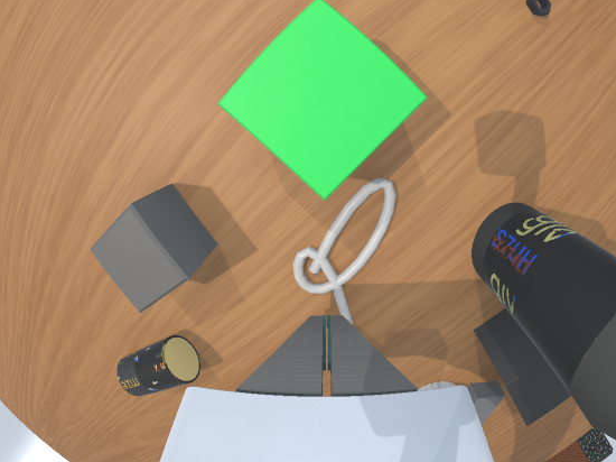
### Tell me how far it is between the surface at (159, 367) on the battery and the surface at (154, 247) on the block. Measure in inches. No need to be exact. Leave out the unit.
4

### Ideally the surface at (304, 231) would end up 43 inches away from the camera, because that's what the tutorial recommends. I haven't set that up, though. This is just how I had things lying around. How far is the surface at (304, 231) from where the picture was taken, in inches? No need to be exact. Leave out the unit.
6

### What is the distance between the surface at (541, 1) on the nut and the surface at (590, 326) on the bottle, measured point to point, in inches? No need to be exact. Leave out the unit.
6

